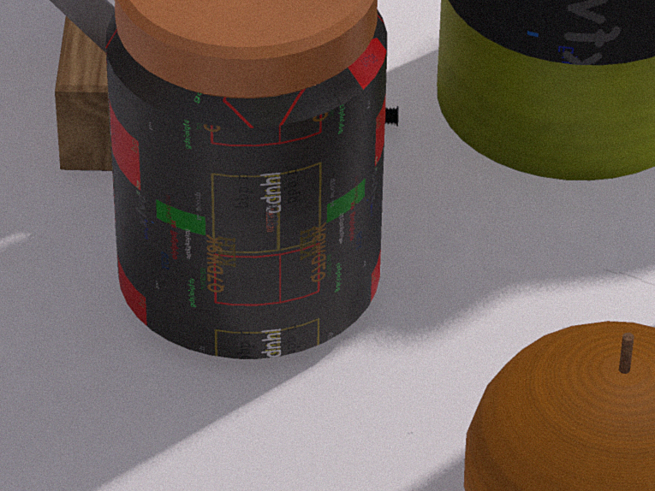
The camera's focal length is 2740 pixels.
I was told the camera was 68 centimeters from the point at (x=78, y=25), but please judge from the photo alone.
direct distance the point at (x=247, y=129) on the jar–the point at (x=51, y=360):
9.5 centimeters
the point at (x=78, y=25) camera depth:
74.3 centimeters
